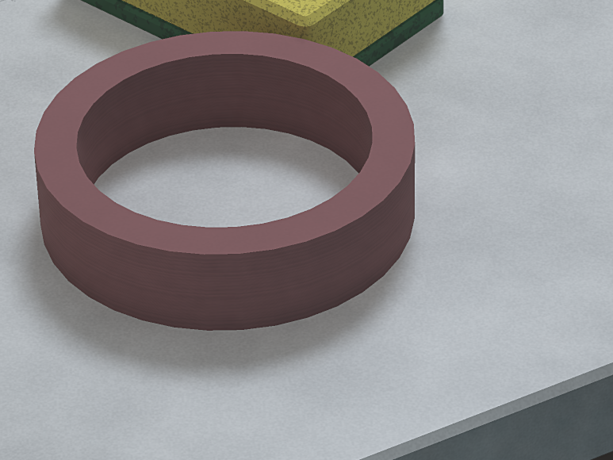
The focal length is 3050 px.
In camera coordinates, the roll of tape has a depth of 74.4 cm.
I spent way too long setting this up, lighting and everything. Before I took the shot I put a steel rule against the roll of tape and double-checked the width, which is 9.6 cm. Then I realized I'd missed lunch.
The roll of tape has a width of 9.6 cm.
